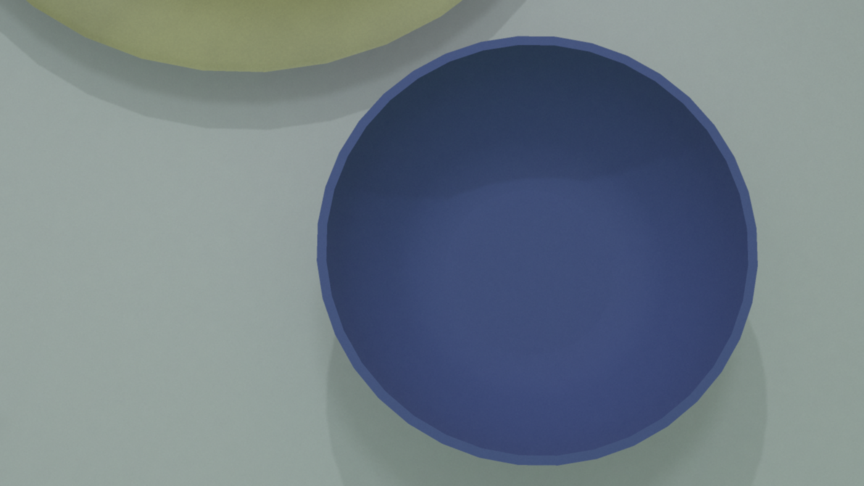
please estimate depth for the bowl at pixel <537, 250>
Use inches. 22.9 inches
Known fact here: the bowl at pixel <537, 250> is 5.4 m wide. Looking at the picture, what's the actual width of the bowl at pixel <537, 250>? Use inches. About 5.4 inches, going by the photo. Is 5.4 m a typo?
